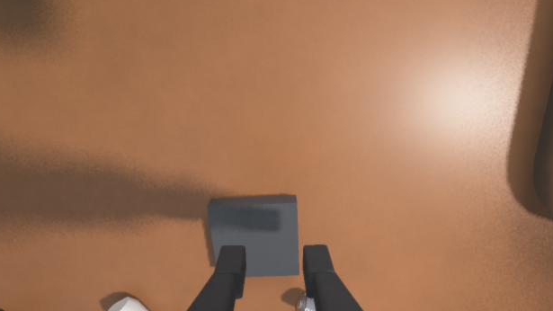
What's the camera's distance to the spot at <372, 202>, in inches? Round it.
6 inches
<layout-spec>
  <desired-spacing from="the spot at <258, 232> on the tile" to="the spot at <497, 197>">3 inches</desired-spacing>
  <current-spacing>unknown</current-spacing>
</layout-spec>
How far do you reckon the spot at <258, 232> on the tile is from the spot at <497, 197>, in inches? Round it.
5 inches
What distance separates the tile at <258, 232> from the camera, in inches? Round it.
6 inches
